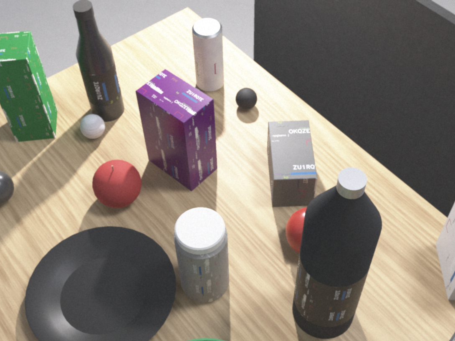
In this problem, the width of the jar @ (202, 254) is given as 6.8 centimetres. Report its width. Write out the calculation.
Physical size: about 6.8 cm (as stated)
There's nothing to calculate: the width is 6.8 cm.
